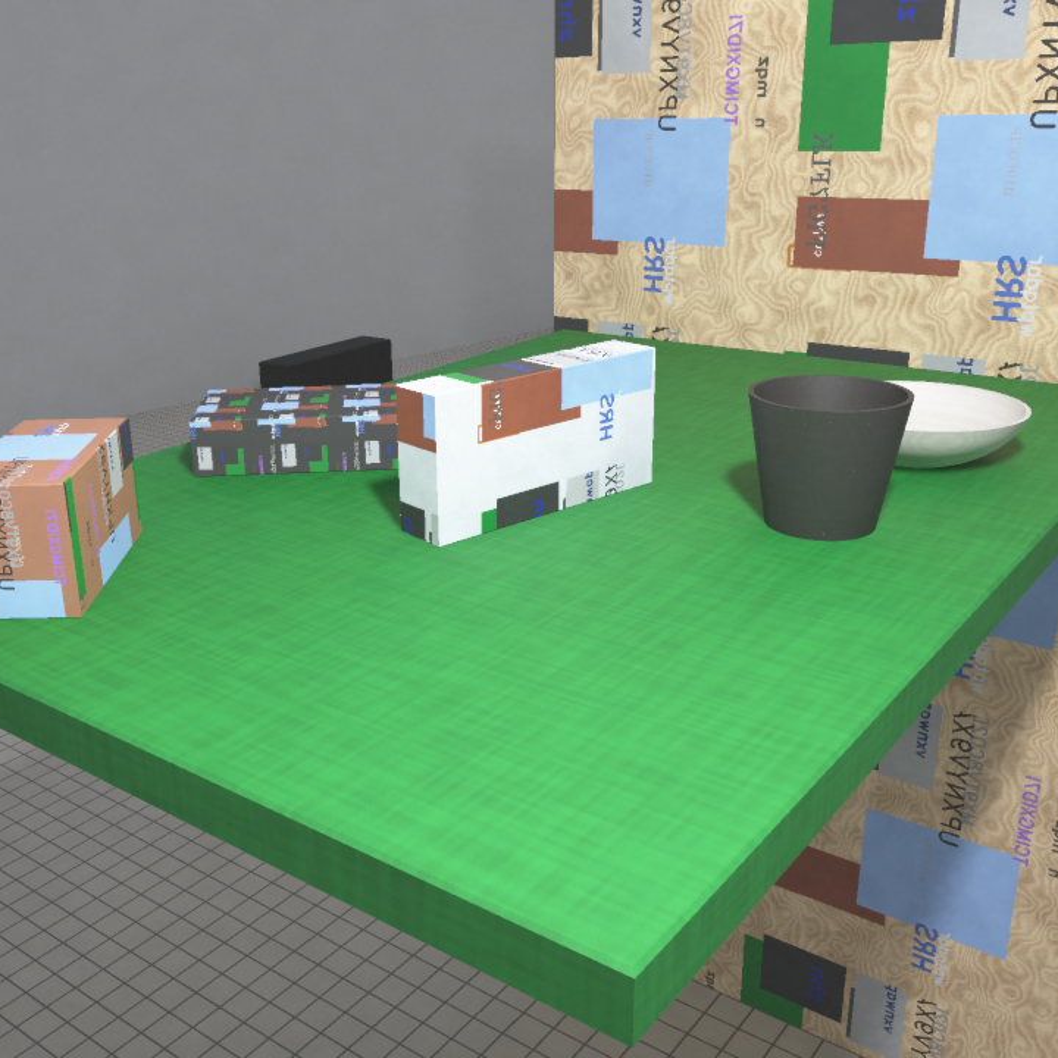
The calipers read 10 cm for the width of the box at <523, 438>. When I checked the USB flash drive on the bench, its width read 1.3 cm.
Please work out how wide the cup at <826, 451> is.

7.7 cm

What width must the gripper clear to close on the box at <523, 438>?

10 cm

